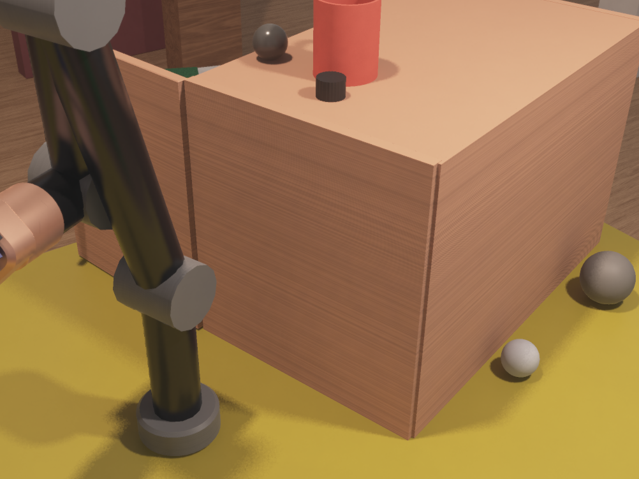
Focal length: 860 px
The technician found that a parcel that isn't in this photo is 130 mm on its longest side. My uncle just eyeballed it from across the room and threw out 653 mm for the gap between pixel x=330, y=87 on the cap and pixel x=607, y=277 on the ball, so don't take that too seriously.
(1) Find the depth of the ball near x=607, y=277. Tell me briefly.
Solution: Approximately 1099 mm.
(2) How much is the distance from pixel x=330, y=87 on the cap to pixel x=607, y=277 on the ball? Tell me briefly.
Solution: Approximately 478 mm.
